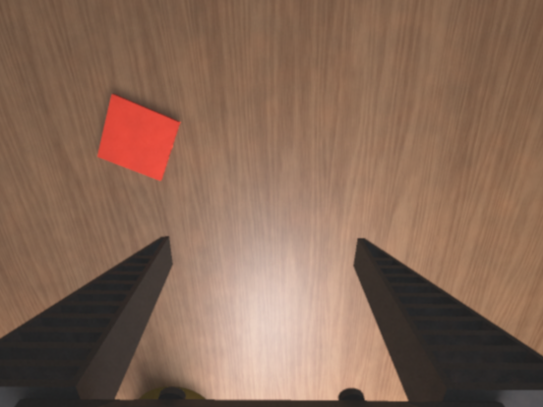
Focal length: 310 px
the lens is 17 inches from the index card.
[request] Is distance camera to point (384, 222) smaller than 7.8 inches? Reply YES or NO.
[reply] NO
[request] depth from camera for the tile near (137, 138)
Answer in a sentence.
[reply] In camera coordinates, the tile near (137, 138) has a depth of 9 inches.
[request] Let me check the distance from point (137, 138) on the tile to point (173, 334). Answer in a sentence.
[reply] Measured point to point, point (137, 138) on the tile and point (173, 334) are 7.9 inches apart.
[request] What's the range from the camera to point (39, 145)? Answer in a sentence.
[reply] The camera depth at point (39, 145) is 9.1 inches.
